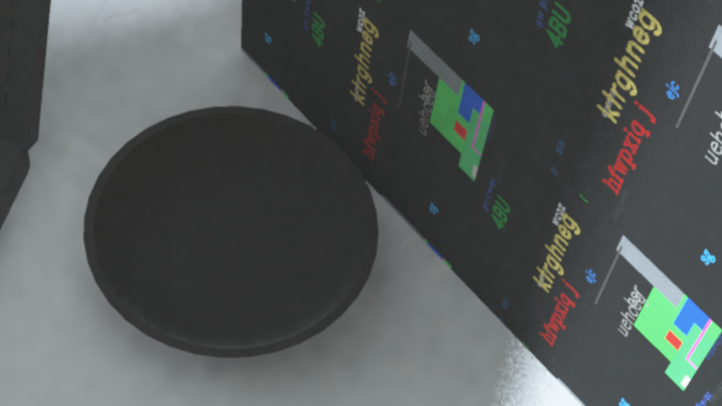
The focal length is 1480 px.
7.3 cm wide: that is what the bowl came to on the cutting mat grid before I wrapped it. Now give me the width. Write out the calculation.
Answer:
True size = 7.3 cm (given)
Answer: 7.3 cm
